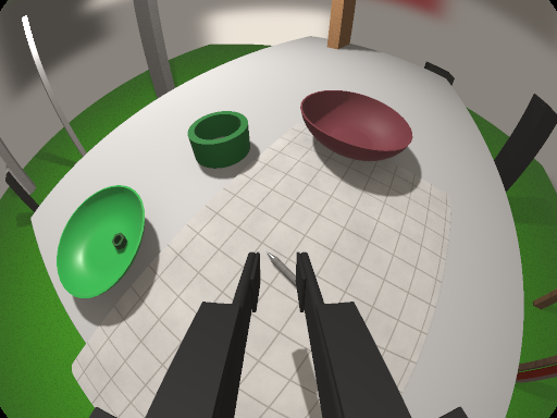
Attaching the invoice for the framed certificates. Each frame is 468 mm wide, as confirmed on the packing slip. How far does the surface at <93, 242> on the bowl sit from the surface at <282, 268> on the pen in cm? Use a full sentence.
The vector from the surface at <282, 268> on the pen to the surface at <93, 242> on the bowl has a length of 28.1 cm.
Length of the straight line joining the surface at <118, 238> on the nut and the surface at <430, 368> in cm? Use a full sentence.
Between the surface at <118, 238> on the nut and the surface at <430, 368>, the distance is 42.4 cm.
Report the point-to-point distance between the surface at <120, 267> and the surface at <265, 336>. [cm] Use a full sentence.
Measured in 3D, the distance from the surface at <120, 267> to the surface at <265, 336> is 19.9 cm.
